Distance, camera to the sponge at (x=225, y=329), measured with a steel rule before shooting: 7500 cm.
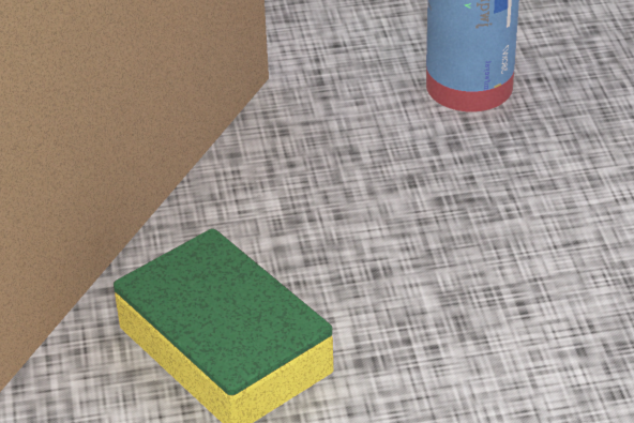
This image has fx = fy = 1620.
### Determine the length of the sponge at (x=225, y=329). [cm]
10.2 cm

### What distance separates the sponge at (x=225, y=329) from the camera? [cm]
It looks closer to 77.5 cm, so I'd double-check that 7500 cm.

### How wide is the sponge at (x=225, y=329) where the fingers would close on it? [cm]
6.9 cm

